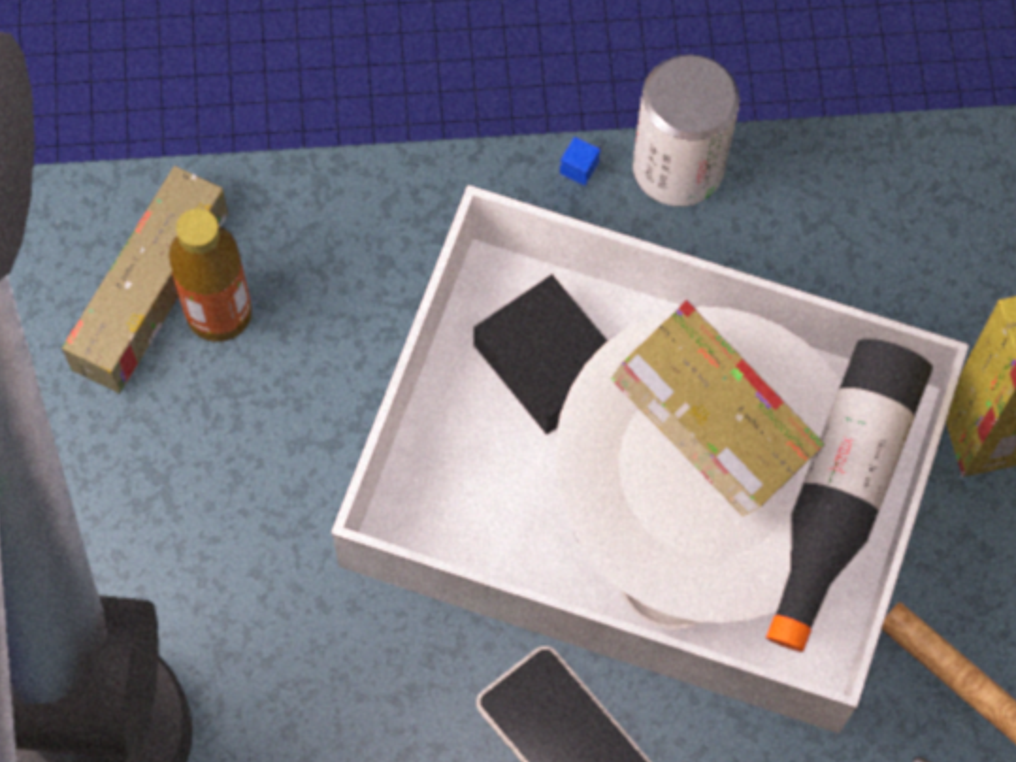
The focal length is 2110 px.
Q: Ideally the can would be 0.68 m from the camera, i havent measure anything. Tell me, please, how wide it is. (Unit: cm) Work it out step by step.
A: Depth: about 161.3 cm
Endpoints: (640, 123), (730, 136)
Apparent span = sqrt((730 - 640)^2 + (136 - 123)^2) = 91 px
True span = depth * apparent span / focal length = 161.3 * 91 / 2110 = 7.0 cm
